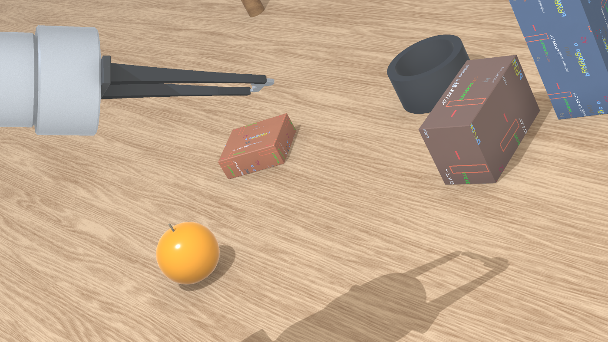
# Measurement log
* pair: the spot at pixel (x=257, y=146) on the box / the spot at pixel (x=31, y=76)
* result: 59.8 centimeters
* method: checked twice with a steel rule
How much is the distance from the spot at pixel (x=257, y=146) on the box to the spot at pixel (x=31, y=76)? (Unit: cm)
59.8 centimeters

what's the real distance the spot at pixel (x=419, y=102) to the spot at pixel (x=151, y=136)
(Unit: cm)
48.1 centimeters

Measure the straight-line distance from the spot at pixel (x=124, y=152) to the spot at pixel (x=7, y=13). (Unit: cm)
106.4 centimeters

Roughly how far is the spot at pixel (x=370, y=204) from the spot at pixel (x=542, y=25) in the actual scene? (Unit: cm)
26.8 centimeters

